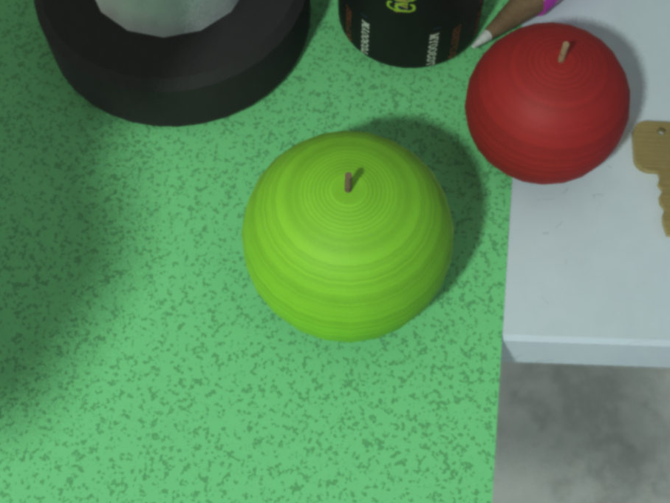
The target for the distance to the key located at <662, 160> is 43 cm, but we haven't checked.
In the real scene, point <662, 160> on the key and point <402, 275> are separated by 15 cm, point to point.
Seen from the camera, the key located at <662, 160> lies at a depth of 44 cm.
